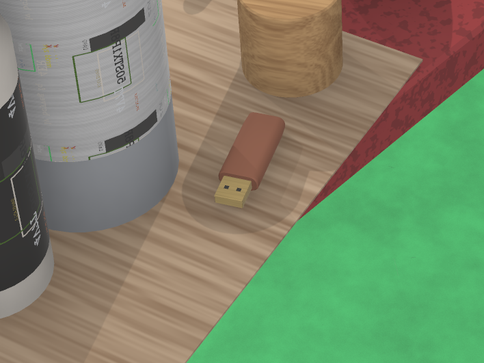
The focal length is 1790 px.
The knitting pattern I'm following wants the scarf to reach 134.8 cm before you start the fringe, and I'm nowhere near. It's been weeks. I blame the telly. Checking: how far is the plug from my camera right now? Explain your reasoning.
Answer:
Actual size ~ 1.7 cm
Endpoints: (230, 151), (266, 168)
Size in the image = sqrt((266 - 230)**2 + (168 - 151)**2) = 40 px
Depth = focal length * actual size / size in the image = 1790 * 1.7 / 40 = 76.1 cm
